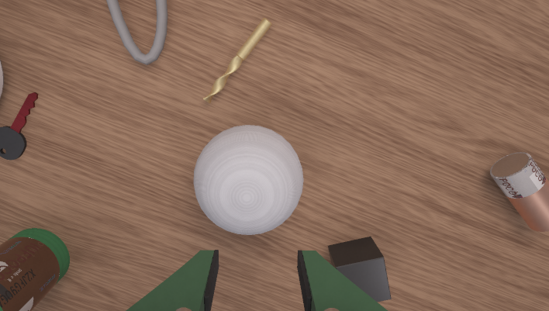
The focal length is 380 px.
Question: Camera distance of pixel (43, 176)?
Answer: 0.264 m

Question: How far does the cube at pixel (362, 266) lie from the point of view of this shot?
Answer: 0.253 m

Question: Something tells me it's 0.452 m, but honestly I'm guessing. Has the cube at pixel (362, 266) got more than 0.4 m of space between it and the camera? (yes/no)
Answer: no

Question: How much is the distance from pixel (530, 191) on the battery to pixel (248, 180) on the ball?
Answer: 0.185 m

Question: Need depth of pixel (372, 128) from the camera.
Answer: 0.265 m

